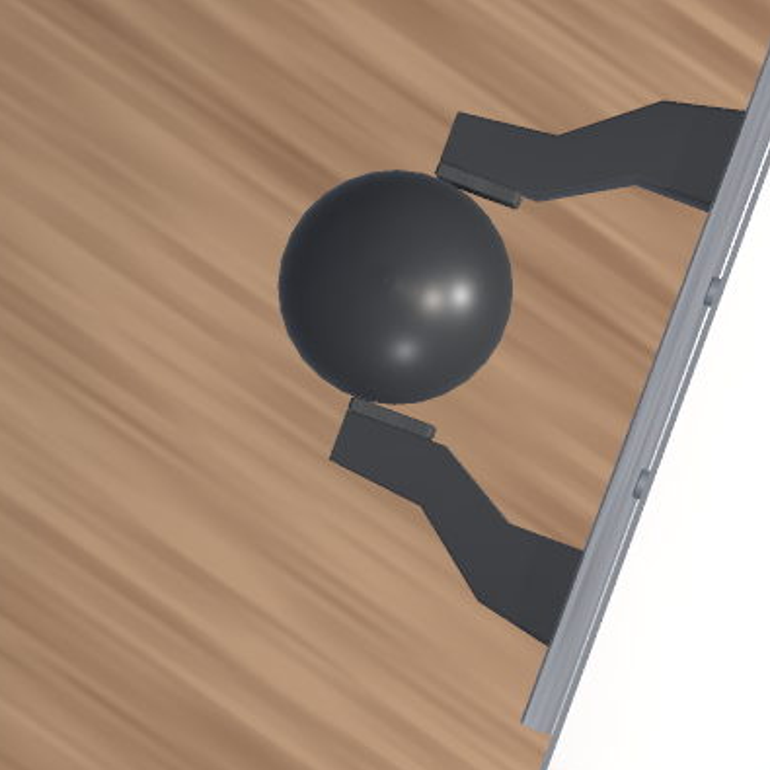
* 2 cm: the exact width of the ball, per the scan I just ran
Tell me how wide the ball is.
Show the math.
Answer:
Real span = 2.0 cm (from the question)
Answer: 2.0 cm
